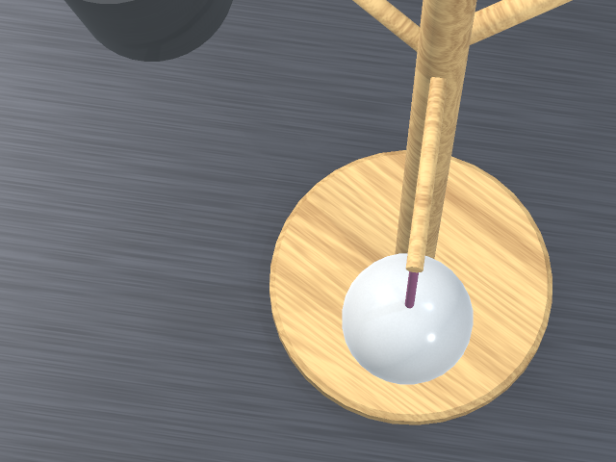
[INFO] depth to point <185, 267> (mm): 1261
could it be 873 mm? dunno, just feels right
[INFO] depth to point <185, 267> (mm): 1261
